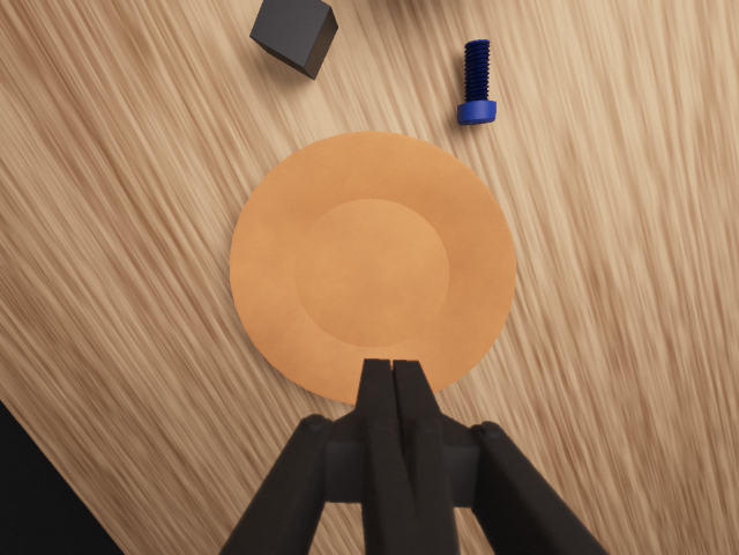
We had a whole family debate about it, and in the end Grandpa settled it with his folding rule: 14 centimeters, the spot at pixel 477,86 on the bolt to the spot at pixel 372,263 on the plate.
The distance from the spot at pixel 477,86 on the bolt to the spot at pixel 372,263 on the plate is 14 centimeters.
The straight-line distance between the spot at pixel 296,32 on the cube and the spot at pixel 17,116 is 22 centimeters.
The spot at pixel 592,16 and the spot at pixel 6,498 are 72 centimeters apart.
